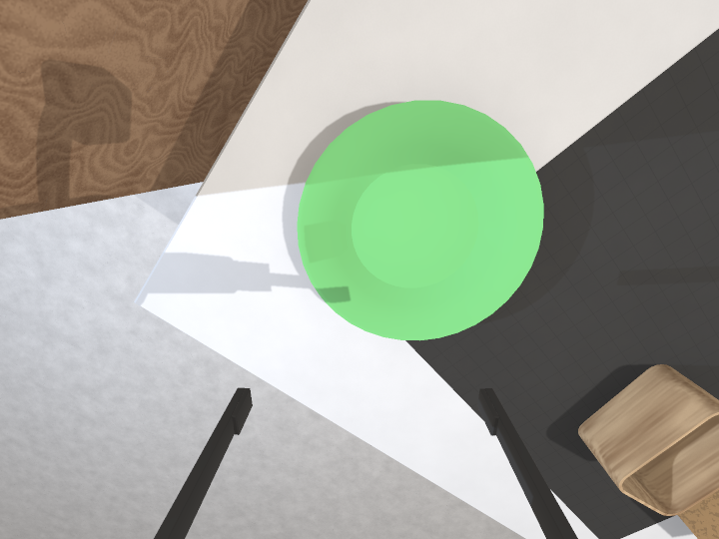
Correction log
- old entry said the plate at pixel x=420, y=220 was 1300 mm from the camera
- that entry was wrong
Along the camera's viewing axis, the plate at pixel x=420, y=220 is 213 mm out.
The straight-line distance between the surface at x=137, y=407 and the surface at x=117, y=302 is 503 mm.
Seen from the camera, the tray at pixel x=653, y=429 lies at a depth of 232 mm.
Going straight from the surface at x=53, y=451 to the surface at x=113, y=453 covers 281 mm.
